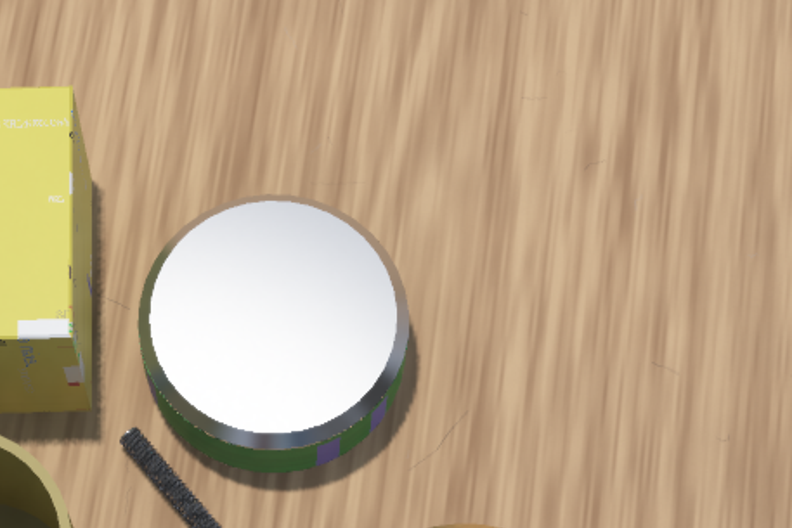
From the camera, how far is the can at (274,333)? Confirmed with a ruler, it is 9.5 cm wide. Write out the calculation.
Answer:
True size = 9.5 cm (your figure)
Endpoints: (139, 334), (408, 334)
Apparent size = 408 - 139 = 269 px
Focal length ≈ 2300 px
Depth = focal length × true size / apparent size = 2300 × 9.5 / 269 = 81.2 cm
